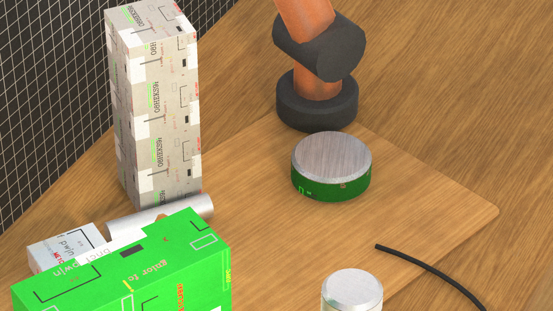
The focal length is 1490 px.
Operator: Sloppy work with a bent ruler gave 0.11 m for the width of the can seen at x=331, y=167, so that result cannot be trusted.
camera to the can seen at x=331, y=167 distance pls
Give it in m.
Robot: About 1.55 m
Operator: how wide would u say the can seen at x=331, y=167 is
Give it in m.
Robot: About 0.08 m
